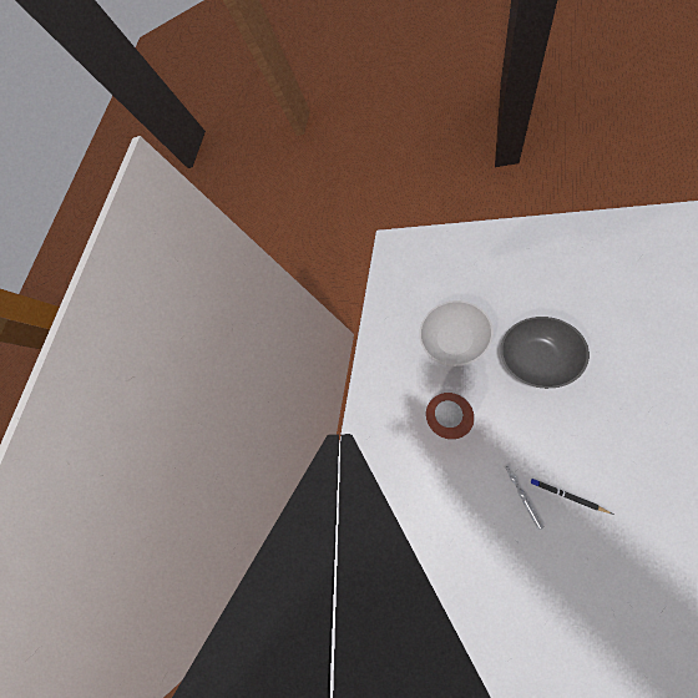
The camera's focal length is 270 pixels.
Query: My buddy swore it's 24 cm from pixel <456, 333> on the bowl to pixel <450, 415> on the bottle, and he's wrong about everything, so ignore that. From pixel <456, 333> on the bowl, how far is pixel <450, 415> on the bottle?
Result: 17.9 cm
